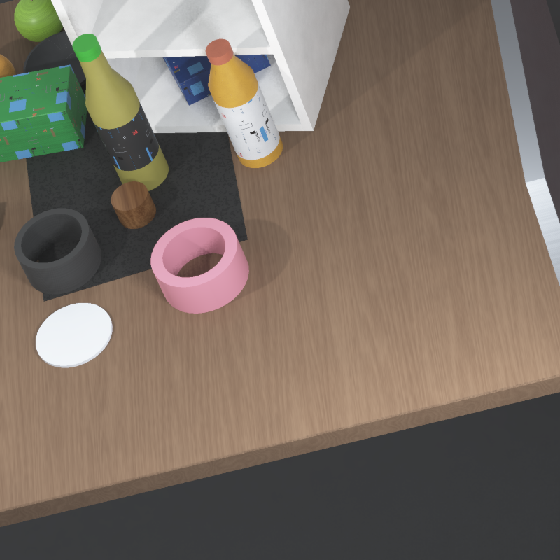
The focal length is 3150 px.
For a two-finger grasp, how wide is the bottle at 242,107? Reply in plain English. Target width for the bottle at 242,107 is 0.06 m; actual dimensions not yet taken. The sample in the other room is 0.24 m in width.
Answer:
The true width of the bottle at 242,107 is 0.05 m.
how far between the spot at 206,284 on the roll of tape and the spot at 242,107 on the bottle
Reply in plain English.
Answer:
A straight line from the spot at 206,284 on the roll of tape to the spot at 242,107 on the bottle would be 0.23 m long.
